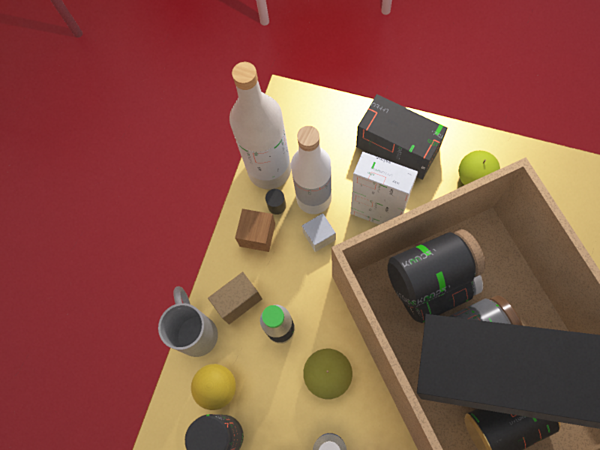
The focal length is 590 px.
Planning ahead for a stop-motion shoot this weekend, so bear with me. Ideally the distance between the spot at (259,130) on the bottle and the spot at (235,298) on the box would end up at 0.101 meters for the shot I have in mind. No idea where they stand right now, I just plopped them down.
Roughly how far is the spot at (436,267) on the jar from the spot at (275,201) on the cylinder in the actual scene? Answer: 0.299 meters
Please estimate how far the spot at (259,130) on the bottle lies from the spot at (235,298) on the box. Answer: 0.255 meters
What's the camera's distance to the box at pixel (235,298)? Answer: 0.895 meters
